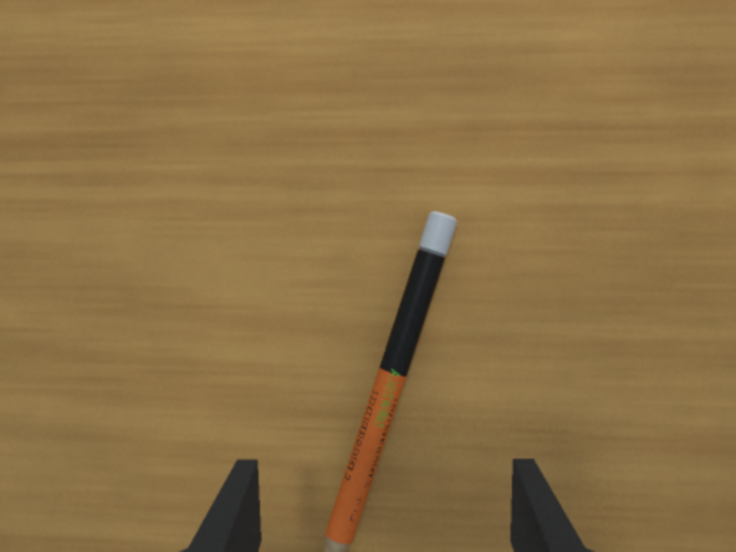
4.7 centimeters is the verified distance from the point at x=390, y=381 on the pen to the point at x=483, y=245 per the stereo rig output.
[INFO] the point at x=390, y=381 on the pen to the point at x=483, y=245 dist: 4.7 centimeters
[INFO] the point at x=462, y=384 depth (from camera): 20.5 centimeters
